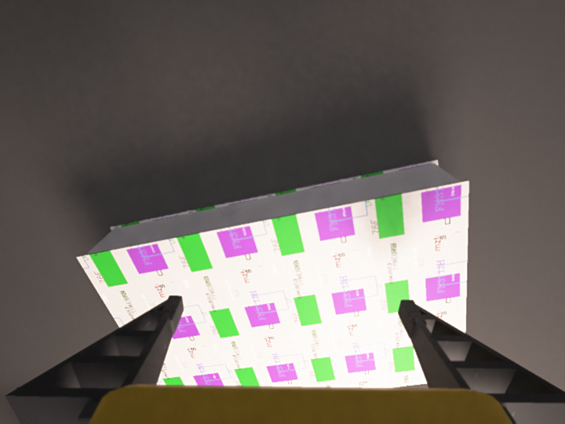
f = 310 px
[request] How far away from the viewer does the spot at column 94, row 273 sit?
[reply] roughly 6.9 inches
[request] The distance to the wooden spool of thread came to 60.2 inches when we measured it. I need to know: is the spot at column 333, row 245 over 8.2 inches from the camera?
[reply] no
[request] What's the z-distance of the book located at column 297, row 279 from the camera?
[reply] roughly 6.7 inches
